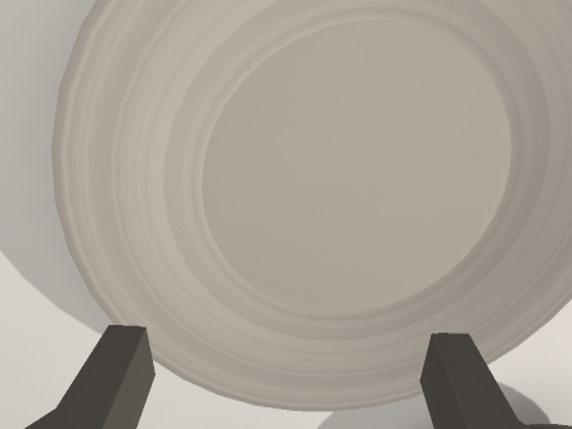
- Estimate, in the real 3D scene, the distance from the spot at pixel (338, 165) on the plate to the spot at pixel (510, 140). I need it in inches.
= 3.3
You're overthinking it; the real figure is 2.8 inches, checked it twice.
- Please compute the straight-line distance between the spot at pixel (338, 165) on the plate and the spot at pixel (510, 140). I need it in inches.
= 2.8
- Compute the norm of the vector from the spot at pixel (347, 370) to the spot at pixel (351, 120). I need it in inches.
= 4.8
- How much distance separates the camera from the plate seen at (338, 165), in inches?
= 6.6
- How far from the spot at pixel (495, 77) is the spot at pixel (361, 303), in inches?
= 4.4
